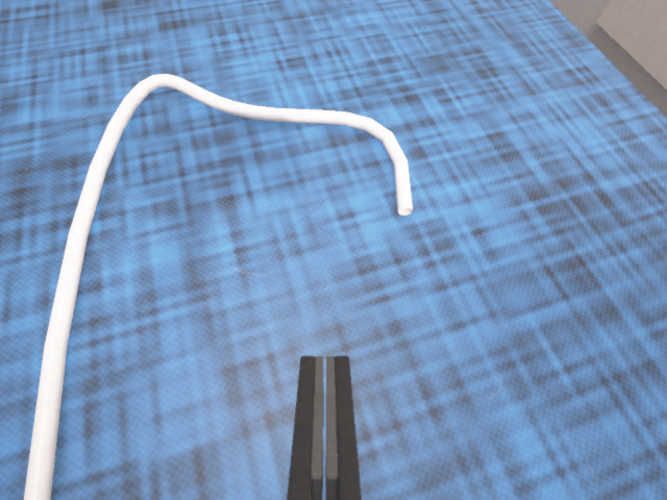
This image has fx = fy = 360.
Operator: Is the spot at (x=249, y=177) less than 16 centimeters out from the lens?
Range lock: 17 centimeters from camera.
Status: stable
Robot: no
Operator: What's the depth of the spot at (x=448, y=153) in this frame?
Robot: ~18 centimeters
